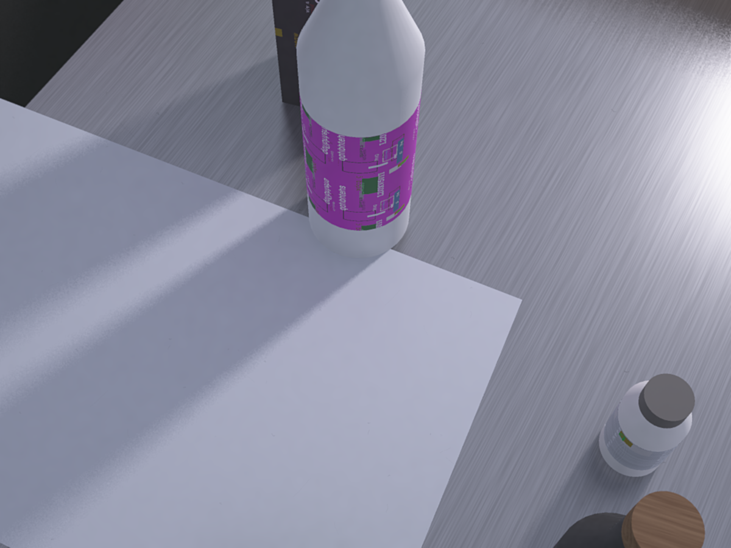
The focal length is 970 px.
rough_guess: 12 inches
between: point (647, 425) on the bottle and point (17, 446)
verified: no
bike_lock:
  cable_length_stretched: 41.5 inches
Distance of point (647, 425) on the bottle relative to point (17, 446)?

approx. 16 inches

